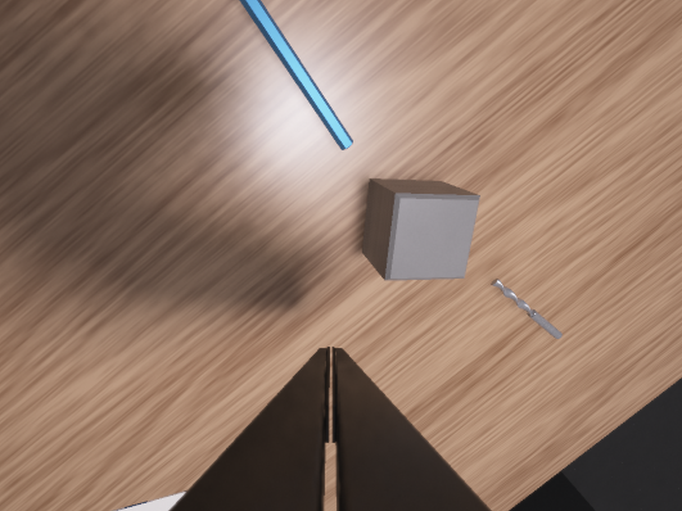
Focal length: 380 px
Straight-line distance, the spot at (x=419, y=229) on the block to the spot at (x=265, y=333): 83 mm.
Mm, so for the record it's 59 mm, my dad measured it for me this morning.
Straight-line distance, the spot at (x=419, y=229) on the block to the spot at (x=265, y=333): 59 mm.
